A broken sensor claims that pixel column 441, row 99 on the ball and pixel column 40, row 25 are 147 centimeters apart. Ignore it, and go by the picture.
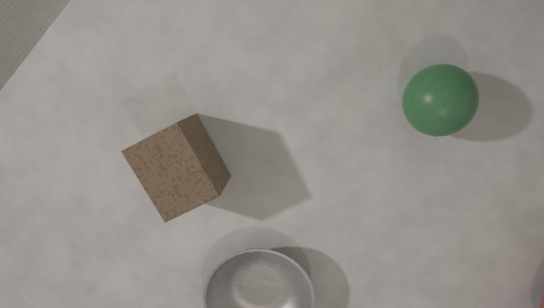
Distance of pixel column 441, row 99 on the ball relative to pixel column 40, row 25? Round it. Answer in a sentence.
A straight line from pixel column 441, row 99 on the ball to pixel column 40, row 25 would be 117 centimeters long.
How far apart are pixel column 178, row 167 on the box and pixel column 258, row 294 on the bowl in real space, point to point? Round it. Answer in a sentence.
The direct distance between pixel column 178, row 167 on the box and pixel column 258, row 294 on the bowl works out to 19 centimeters.
